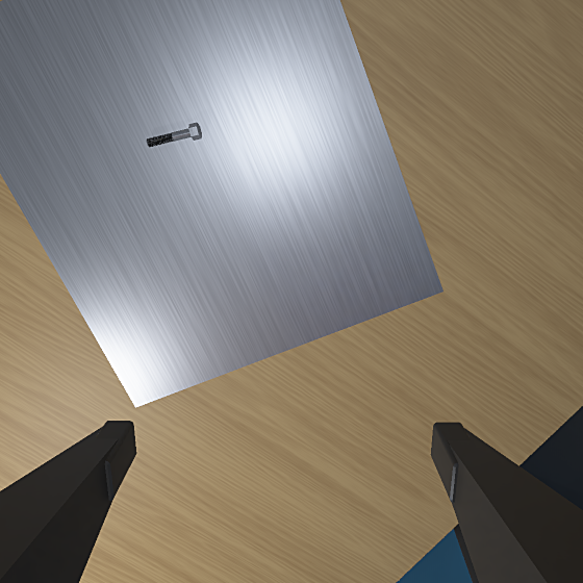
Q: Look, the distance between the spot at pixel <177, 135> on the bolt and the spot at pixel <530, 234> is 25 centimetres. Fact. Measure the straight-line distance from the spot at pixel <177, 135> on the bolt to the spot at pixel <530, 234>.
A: It's 25 centimetres, as stated.
